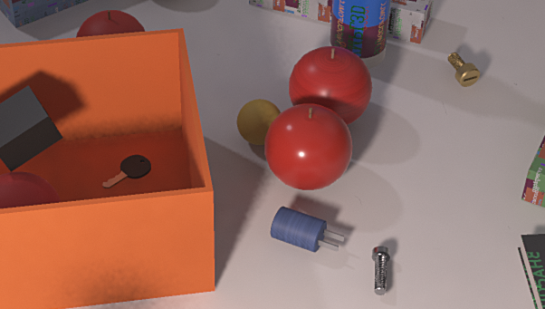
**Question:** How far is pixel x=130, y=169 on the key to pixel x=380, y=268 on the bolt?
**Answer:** 248 mm

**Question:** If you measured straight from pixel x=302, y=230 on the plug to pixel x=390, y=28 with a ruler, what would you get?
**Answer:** 307 mm

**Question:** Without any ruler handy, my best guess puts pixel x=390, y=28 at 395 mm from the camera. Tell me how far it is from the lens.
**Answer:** 1214 mm

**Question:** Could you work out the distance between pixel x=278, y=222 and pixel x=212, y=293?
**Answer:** 83 mm

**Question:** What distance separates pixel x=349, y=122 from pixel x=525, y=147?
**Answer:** 168 mm

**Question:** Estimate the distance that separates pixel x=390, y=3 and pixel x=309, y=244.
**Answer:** 284 mm

